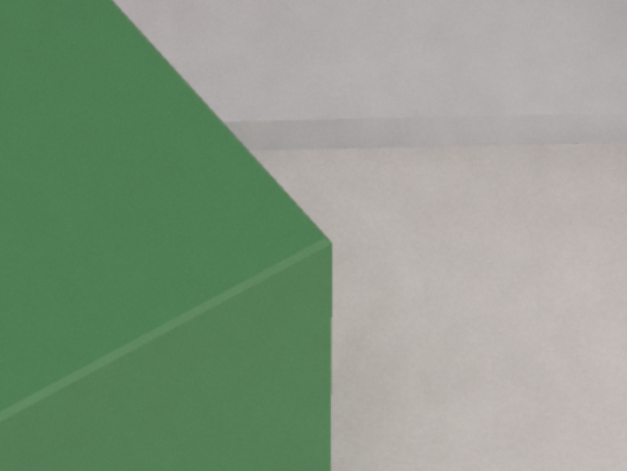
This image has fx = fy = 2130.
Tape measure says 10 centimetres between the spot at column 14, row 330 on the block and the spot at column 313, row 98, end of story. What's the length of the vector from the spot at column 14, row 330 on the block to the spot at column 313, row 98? It comes to 10 centimetres.
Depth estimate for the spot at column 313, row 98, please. That's 31.3 centimetres.
